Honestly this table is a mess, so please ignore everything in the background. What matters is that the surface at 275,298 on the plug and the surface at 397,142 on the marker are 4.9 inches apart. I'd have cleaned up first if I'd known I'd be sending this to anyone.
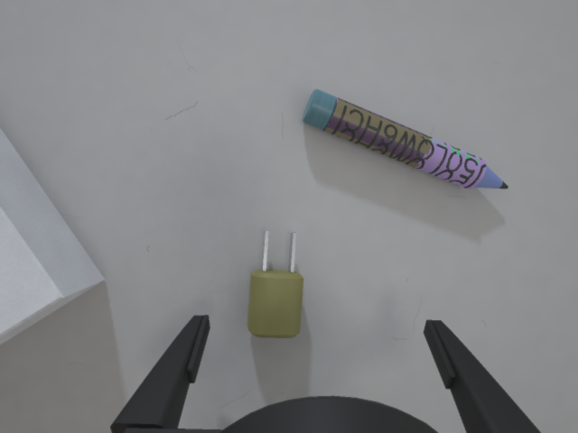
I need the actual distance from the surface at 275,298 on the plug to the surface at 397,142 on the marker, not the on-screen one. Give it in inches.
4.9
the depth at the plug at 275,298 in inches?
8.3
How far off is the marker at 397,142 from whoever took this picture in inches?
9.3
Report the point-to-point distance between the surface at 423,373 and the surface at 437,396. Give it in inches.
0.8
